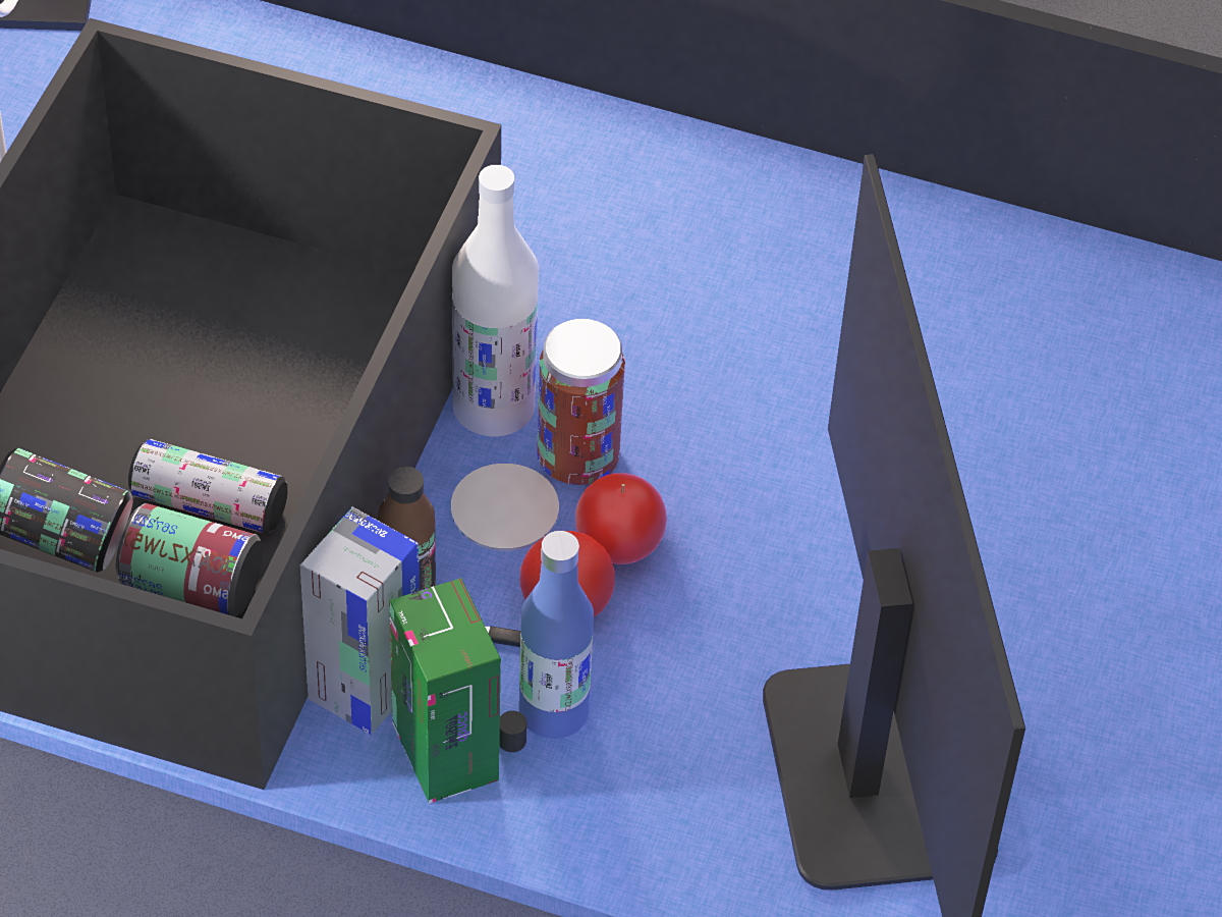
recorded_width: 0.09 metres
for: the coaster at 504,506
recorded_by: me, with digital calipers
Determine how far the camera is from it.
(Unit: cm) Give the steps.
True span ≈ 9.0 cm (given)
Opposite edges: (451, 507), (558, 507)
Span in the image = 558 - 451 = 107 px
Focal length ≈ 3330 px
Depth = focal length * true span / span in the image = 3330 * 9.0 / 107 = 280.1 cm
